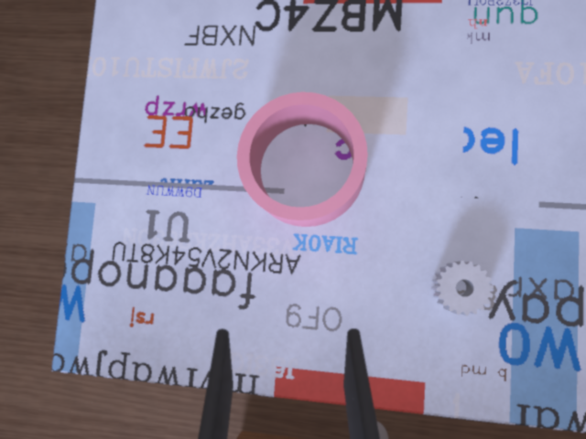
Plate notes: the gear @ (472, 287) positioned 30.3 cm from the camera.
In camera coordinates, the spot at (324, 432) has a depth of 106.6 cm.
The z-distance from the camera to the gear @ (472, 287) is 30.3 cm.
